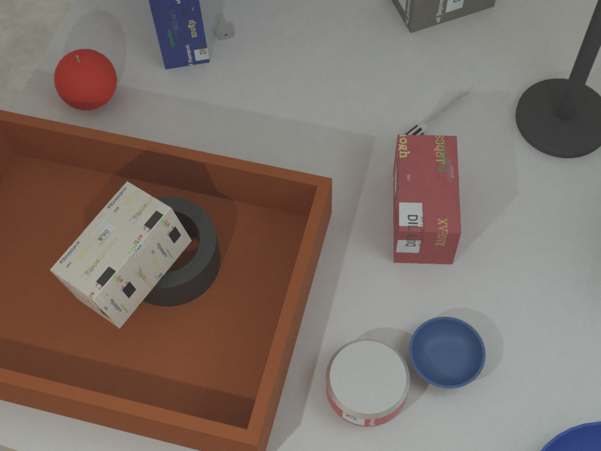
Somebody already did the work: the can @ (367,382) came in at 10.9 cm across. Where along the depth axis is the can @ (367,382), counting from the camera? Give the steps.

True size = 10.9 cm (given)
Edges: (325, 382), (409, 382)
Size in the image = 409 - 325 = 84 px
Focal length ≈ 920 px
Distance = focal length · true size / size in the image = 920 · 10.9 / 84 = 119.4 cm
